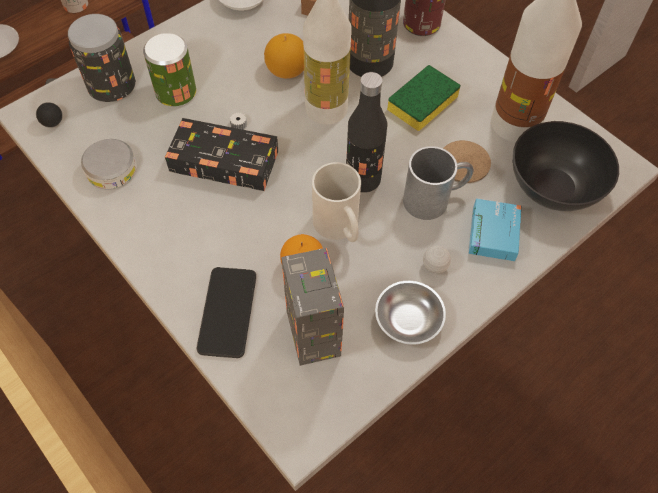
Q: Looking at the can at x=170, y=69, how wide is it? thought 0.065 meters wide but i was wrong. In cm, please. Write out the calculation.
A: Depth ≈ 121.4 cm
Endpoints: (149, 75), (190, 64)
Span in the image = √((190 - 149)² + (75 - 64)²) = 42 px
Focal length ≈ 710 px
Physical span = depth · span in the image / focal length = 121.4 · 42 / 710 = 7.2 cm
